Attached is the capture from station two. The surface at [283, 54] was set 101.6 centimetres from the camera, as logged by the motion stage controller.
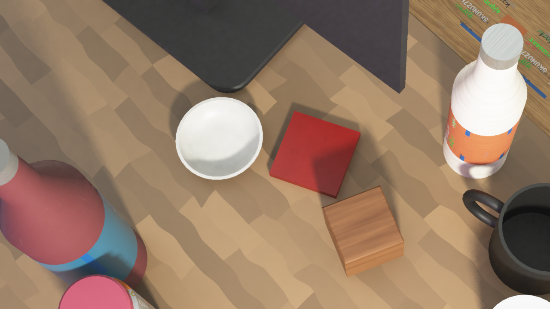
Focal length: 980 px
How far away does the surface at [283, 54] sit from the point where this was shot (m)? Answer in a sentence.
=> In camera coordinates, the surface at [283, 54] has a depth of 1.016 m.
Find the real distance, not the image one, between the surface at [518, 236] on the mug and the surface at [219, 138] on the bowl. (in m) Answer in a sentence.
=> A string stretched from the surface at [518, 236] on the mug to the surface at [219, 138] on the bowl would measure 0.308 m.
